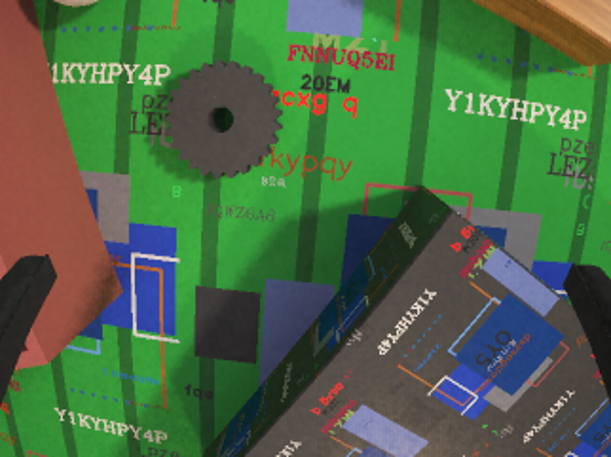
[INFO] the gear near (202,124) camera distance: 20.2 centimeters
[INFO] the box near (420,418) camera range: 18.3 centimeters
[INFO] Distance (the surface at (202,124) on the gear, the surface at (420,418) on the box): 15.4 centimeters
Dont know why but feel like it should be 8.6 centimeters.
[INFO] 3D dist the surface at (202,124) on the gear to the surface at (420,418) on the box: 15.4 centimeters
